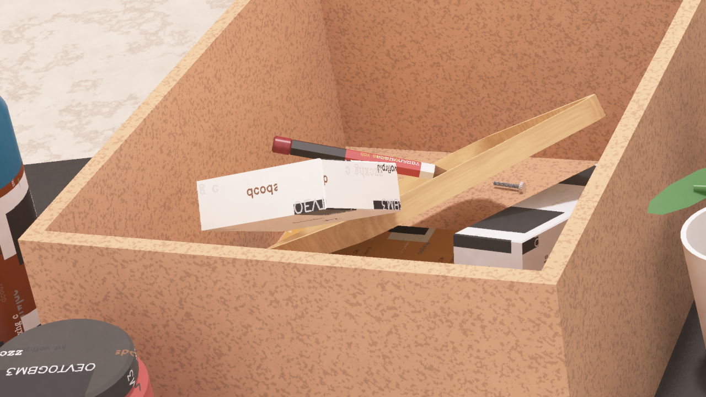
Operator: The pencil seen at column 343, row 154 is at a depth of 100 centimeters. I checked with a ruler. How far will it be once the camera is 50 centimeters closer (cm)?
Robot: 50 centimeters.
